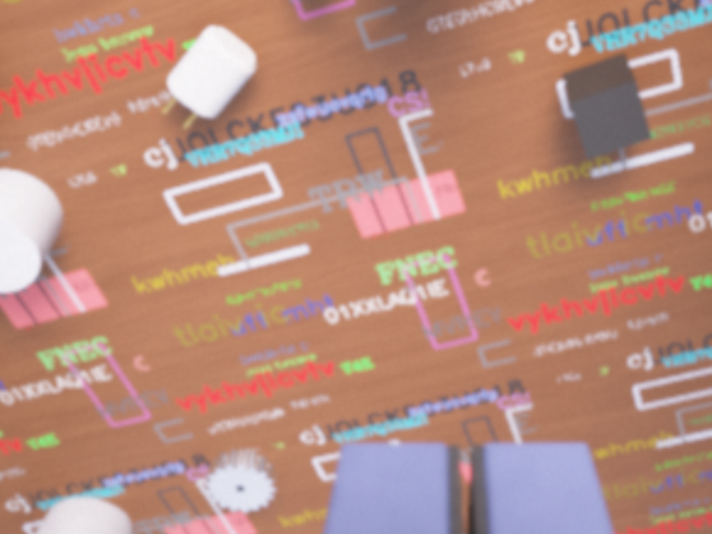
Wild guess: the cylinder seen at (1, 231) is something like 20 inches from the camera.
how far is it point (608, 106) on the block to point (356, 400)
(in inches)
10.7 inches

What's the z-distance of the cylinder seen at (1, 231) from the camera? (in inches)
21.3 inches

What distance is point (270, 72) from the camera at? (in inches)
20.6 inches

